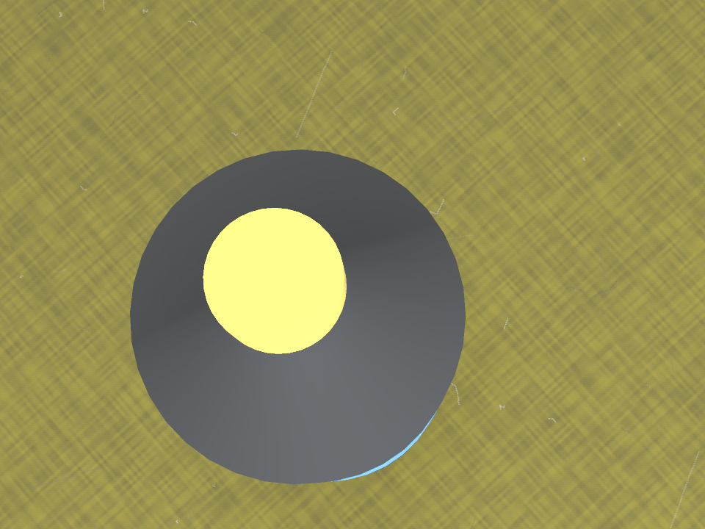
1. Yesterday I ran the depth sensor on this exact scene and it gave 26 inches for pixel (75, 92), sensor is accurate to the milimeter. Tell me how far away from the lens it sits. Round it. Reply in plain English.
It's 26 inches away.
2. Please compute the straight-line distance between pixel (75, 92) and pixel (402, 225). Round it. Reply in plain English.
I get 12 inches.
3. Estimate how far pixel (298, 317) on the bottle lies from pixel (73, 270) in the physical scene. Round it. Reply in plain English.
It comes to 13 inches.
